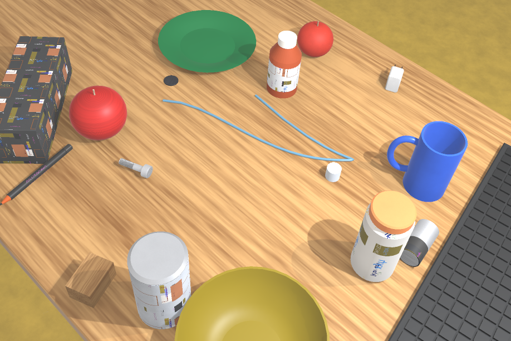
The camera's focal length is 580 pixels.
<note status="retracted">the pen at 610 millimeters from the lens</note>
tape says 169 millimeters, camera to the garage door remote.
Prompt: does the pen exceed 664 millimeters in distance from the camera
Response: Yep.

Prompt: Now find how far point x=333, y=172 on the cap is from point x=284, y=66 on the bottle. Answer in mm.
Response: 194 millimeters.

